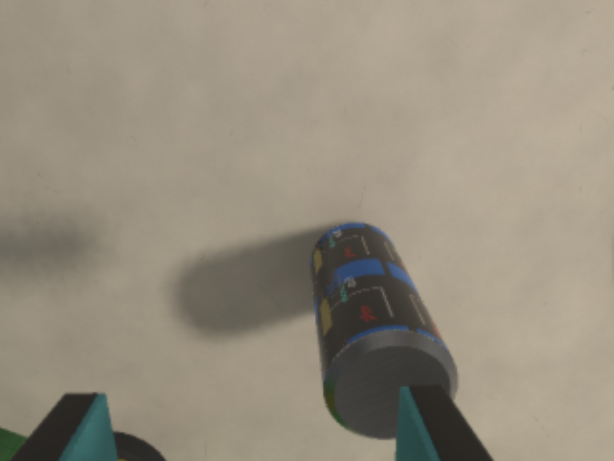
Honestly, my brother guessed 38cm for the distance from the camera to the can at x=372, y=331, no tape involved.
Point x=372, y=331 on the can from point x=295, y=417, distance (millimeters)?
199

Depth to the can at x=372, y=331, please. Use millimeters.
189

